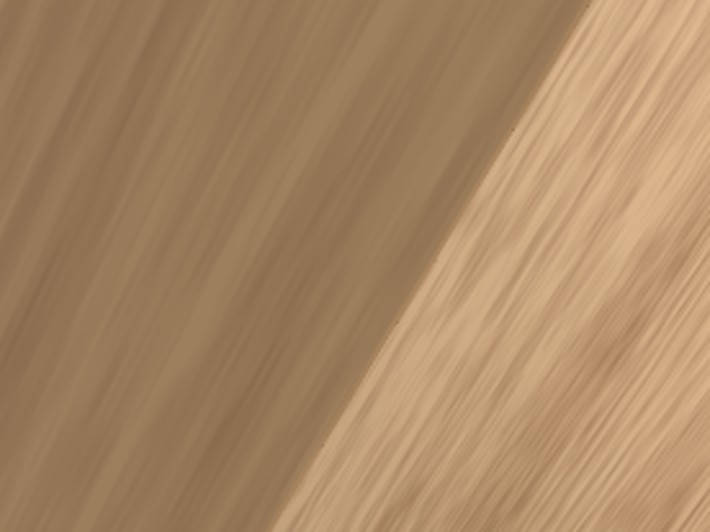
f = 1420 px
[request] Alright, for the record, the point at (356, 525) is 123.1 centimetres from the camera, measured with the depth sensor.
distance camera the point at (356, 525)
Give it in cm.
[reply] It's 123.1 centimetres, as stated.
